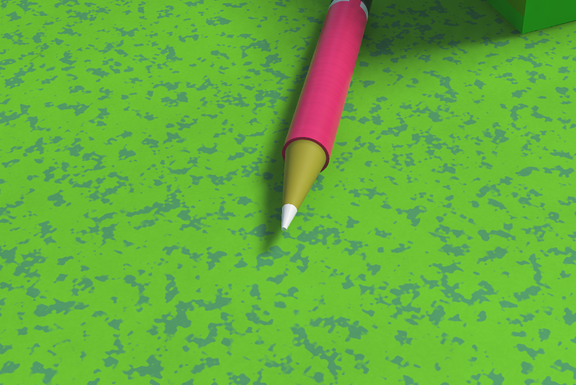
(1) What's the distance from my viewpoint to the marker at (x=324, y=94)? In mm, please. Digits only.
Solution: 264
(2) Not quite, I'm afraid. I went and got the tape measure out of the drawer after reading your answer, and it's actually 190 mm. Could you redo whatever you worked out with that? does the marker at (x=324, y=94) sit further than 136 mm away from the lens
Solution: yes
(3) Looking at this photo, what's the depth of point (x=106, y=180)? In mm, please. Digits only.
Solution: 186
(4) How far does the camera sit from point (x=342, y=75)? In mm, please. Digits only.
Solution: 196
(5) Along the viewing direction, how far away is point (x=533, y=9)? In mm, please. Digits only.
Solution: 214
